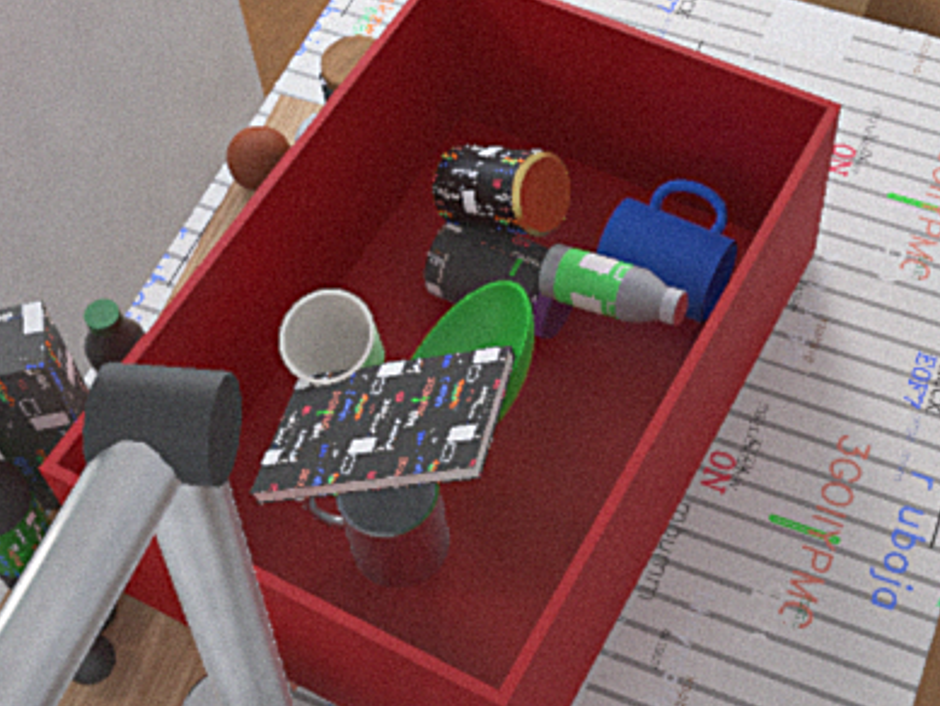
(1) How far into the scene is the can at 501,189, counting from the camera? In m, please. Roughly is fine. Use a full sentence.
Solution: The camera is separated from the can at 501,189 by 1.4 metres.
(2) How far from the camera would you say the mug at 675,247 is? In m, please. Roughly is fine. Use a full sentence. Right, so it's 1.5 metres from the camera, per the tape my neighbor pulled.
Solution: Measured from the camera, the mug at 675,247 is 1.5 metres away.
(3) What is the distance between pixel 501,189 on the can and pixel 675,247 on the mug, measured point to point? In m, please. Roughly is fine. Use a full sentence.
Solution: Taking depth into account, pixel 501,189 on the can and pixel 675,247 on the mug are 0.2 metres apart.
